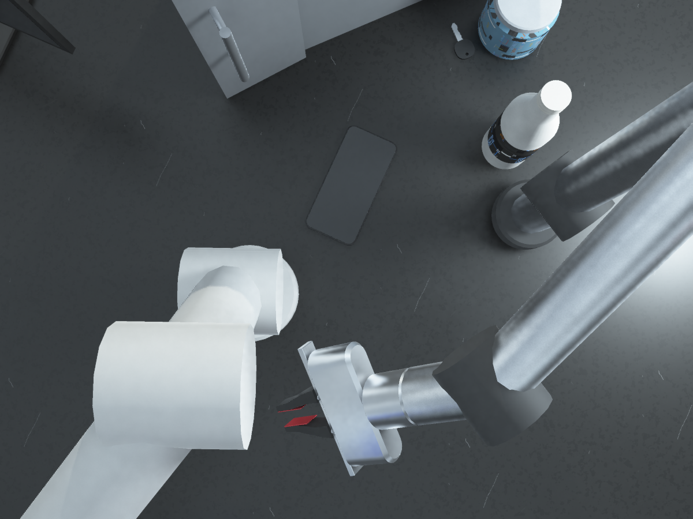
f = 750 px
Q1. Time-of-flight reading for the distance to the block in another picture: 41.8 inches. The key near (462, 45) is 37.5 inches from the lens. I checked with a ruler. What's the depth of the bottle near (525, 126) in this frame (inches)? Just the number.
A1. 30.8

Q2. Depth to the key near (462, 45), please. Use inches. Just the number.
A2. 37.5

